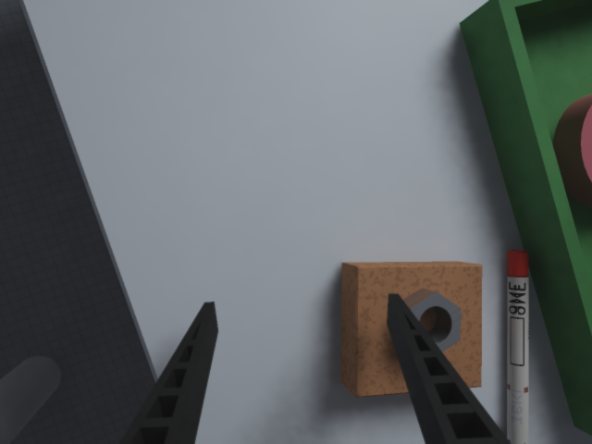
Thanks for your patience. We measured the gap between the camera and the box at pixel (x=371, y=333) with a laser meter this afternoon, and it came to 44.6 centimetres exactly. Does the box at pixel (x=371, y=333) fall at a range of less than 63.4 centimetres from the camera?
yes
